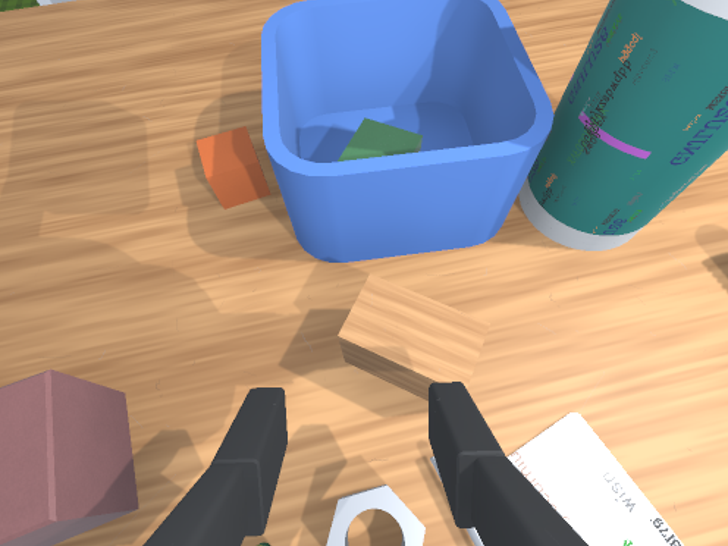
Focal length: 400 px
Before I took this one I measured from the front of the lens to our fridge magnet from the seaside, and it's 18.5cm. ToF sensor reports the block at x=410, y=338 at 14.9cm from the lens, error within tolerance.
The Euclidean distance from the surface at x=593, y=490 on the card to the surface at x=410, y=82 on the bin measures 22.6cm.
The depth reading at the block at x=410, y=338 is 14.9cm.
